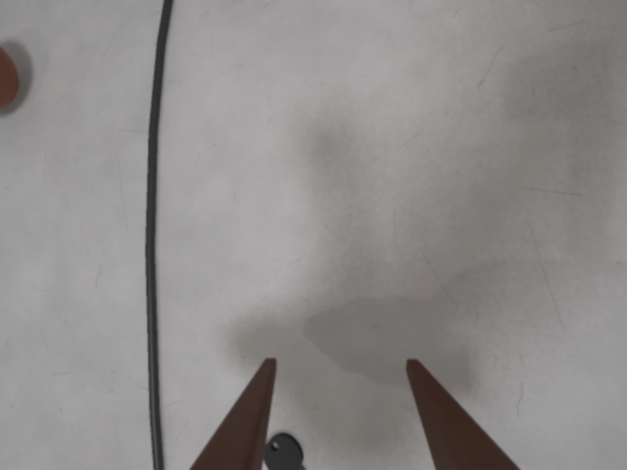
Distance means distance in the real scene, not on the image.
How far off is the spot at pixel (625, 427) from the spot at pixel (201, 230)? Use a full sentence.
The vector from the spot at pixel (201, 230) to the spot at pixel (625, 427) has a length of 21.2 cm.
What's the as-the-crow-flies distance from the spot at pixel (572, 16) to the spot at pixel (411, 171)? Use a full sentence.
Taking depth into account, the spot at pixel (572, 16) and the spot at pixel (411, 171) are 10 cm apart.
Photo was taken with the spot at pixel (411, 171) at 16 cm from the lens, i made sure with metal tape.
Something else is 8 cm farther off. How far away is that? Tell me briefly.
That would be 24 cm.
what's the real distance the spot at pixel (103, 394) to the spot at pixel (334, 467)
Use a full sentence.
A straight line from the spot at pixel (103, 394) to the spot at pixel (334, 467) would be 13.7 cm long.
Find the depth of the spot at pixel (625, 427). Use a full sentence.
The spot at pixel (625, 427) has a depth from the camera of 13 cm.
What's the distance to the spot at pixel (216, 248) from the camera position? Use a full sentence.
The distance between the lens and the spot at pixel (216, 248) is 18.1 cm.
